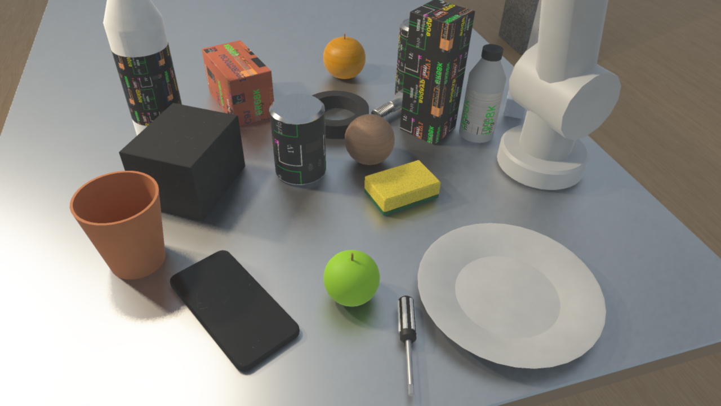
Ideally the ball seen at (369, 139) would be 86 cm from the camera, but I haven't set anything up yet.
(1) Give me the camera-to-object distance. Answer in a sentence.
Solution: Relative to the camera, the ball seen at (369, 139) sits at a depth of 75 cm.
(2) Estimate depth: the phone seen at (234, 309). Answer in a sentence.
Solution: Along the camera's viewing axis, the phone seen at (234, 309) is 58.6 cm out.
